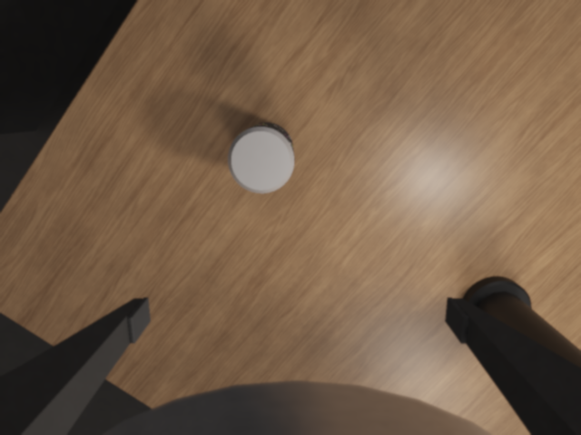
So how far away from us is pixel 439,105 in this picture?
Pixel 439,105 sits about 0.511 m away.
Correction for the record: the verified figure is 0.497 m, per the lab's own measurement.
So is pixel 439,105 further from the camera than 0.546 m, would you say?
no
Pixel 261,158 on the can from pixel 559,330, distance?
I get 0.489 m.
